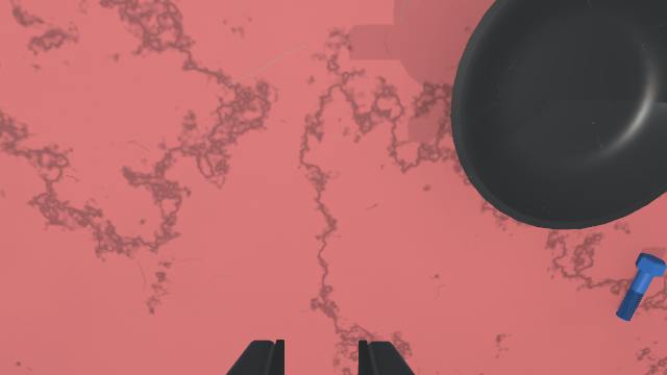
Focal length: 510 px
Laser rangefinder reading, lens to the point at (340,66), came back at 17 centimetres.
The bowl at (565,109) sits 17.7 centimetres from the camera.
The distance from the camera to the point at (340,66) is 17 centimetres.
